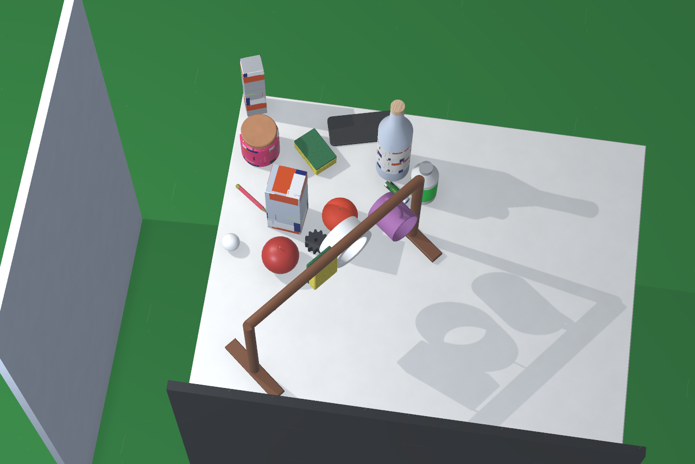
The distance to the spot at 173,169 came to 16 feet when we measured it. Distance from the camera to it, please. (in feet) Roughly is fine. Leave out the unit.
16
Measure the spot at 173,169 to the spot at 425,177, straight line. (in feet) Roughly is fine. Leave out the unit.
4
